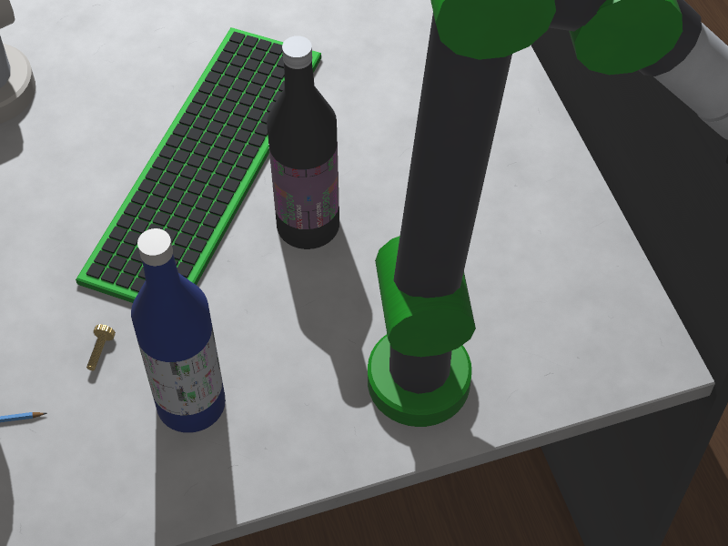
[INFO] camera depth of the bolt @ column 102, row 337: 147 centimeters
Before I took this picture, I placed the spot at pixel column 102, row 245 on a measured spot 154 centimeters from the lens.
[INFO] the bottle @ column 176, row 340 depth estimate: 126 centimeters
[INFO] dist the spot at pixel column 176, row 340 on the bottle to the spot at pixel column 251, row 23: 64 centimeters
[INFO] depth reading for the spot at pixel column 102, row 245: 154 centimeters
